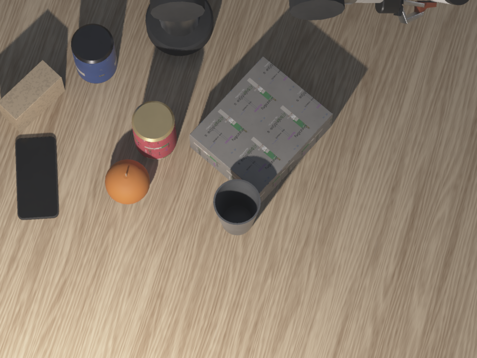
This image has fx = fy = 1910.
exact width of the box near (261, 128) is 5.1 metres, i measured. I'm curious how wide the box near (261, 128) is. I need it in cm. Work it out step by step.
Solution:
5.1 metres can't be right, so I'll go by the picture.
Distance from the camera ≈ 331.3 cm
Endpoints: (221, 173), (300, 87)
Size in pixels = √((300 − 221)² + (173 − 87)²) = 117 px
Actual size = distance from the camera × size in pixels ÷ focal length = 331.3 × 117 ÷ 1910 = 20.3 cm
